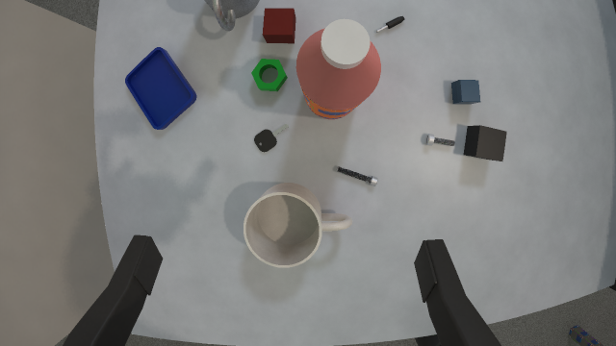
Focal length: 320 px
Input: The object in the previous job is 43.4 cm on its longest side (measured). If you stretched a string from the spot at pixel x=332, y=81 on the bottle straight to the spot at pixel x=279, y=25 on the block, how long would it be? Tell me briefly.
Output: roughly 18.8 cm
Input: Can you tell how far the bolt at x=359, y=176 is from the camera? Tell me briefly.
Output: Maybe 40.4 cm.
